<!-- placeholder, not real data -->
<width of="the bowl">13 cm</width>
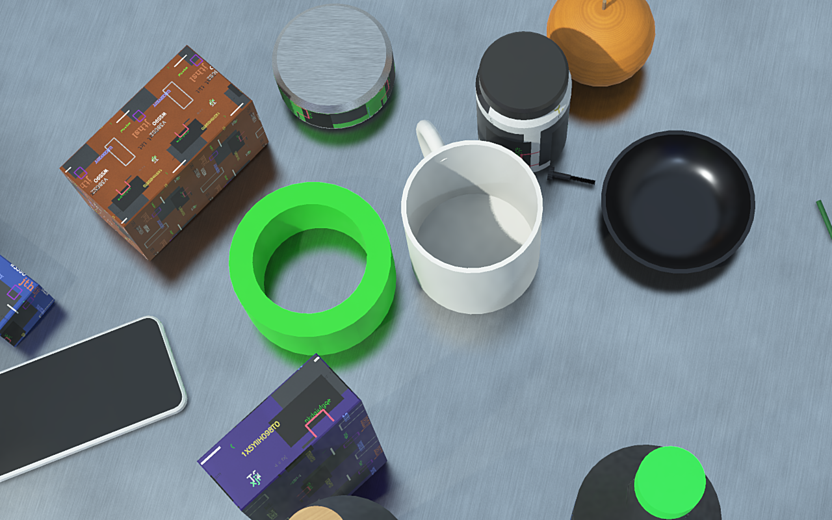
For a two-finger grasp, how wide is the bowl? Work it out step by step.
Distance ≈ 98.1 cm
Endpoints: (601, 202), (754, 202)
Span in the image = 754 - 601 = 153 px
Focal length ≈ 1460 px
Actual span = distance × span in the image / focal length = 98.1 × 153 / 1460 = 10.3 cm
